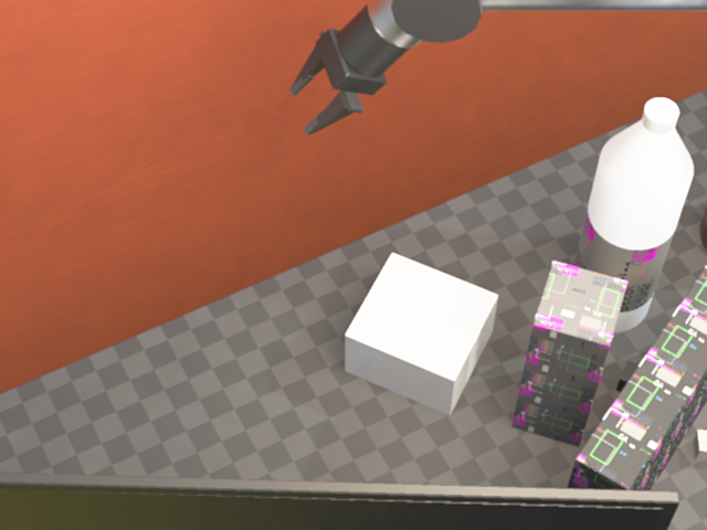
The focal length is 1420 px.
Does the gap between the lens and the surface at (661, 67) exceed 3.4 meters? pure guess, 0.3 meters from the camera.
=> no
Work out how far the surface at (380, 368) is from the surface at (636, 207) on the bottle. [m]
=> It's about 0.3 meters.
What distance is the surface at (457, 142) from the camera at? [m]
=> 2.1 meters or so.
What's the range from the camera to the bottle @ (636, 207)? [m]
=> 1.3 meters.
